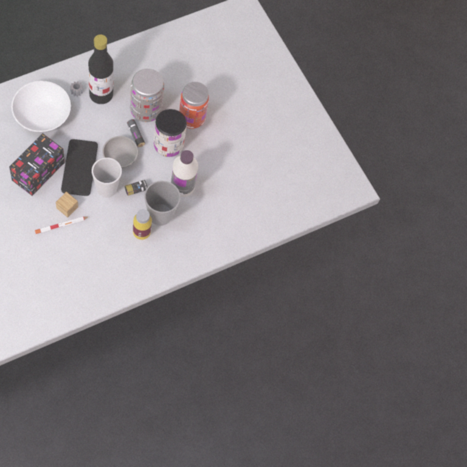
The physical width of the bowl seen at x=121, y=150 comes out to 0.08 m.
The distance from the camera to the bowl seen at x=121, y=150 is 2.46 m.
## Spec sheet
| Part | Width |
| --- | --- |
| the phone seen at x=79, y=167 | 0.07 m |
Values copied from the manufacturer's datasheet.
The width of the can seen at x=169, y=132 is 0.08 m.
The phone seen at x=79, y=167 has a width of 0.07 m.
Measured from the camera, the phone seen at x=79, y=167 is 2.65 m away.
